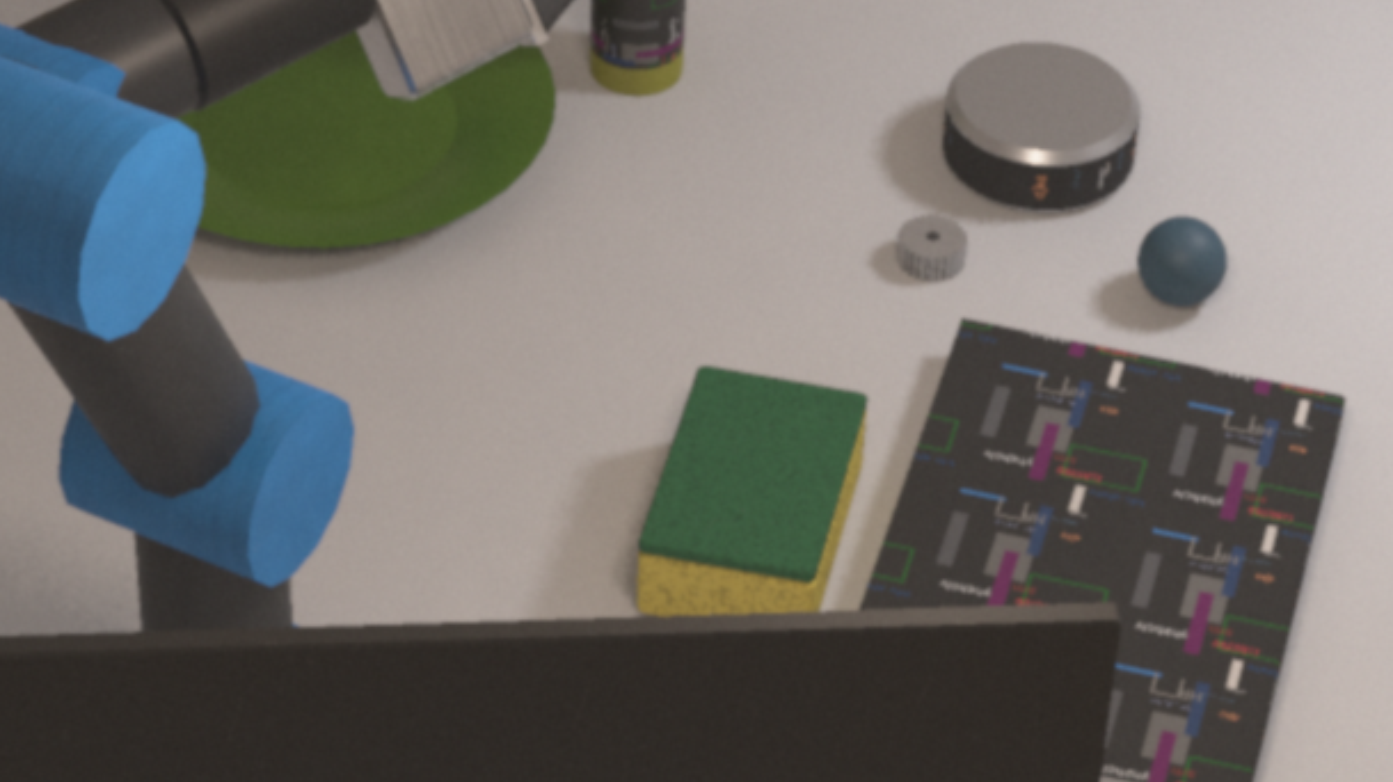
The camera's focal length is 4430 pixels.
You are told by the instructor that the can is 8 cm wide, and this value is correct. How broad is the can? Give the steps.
Real size: about 8.0 cm (as stated)
Answer: 8.0 cm
